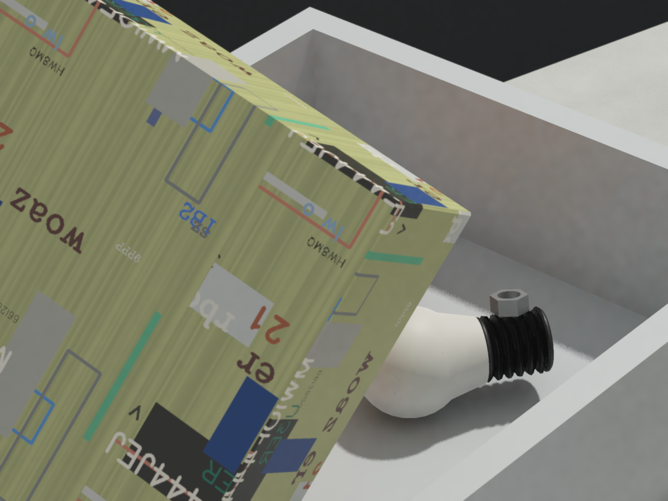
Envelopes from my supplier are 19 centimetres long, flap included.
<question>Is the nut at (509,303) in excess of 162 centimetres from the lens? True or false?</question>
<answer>false</answer>
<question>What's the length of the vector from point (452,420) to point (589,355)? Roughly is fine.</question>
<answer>The distance is about 7 centimetres.</answer>
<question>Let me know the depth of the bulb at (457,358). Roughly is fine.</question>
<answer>111 centimetres, roughly.</answer>
